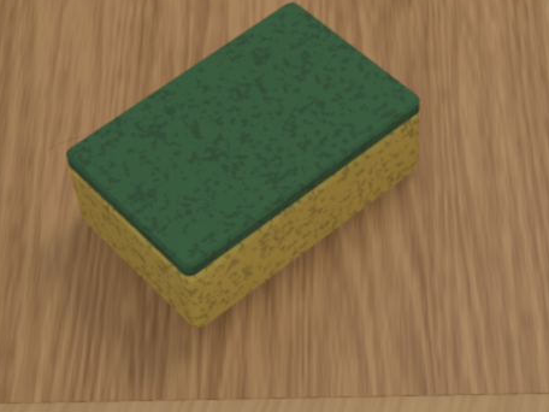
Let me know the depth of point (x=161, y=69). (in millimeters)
544

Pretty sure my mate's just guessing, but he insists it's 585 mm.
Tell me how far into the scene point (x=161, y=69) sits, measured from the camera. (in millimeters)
544

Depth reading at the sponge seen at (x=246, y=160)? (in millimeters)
473

